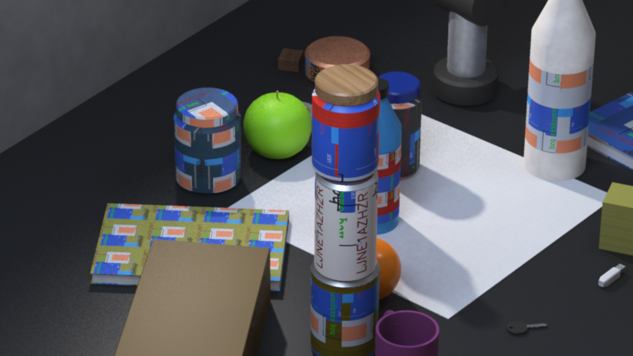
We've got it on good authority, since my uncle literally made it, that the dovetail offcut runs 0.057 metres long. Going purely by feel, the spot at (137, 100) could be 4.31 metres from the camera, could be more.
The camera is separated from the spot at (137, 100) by 3.12 metres.
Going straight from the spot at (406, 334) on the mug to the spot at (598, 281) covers 0.3 metres.
